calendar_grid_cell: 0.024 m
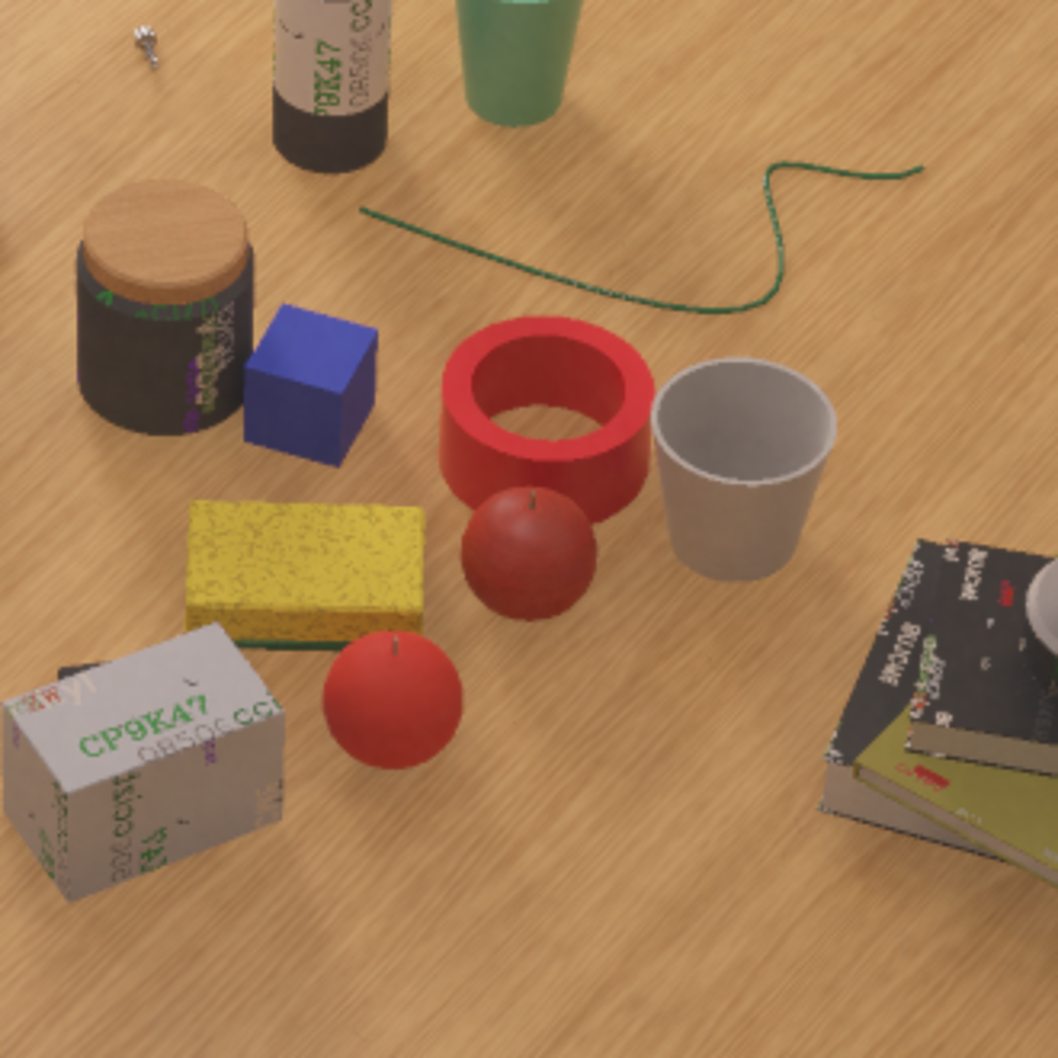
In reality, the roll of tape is 0.1 m wide.
